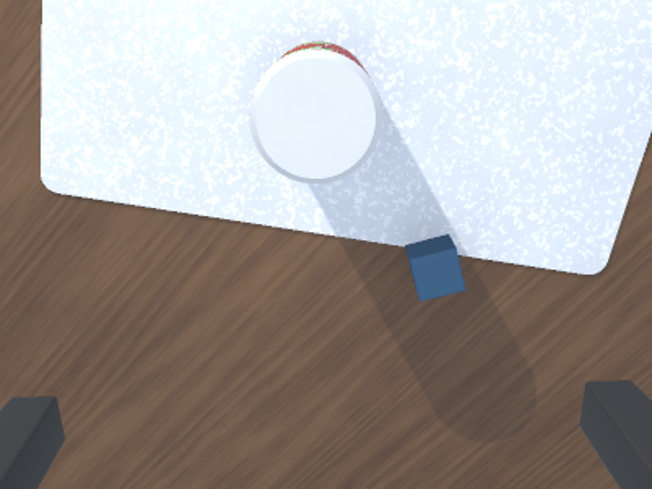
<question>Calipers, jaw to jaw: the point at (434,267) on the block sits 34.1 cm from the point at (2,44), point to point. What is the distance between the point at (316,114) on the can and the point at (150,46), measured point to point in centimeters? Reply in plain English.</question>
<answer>The direct distance between the point at (316,114) on the can and the point at (150,46) works out to 16.3 cm.</answer>
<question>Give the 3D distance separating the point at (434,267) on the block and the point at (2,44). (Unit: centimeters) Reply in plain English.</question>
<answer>Taking depth into account, the point at (434,267) on the block and the point at (2,44) are 34.1 cm apart.</answer>
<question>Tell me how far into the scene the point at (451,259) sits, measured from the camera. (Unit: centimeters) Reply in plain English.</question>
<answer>The distance from the camera to the point at (451,259) is 47.1 cm.</answer>
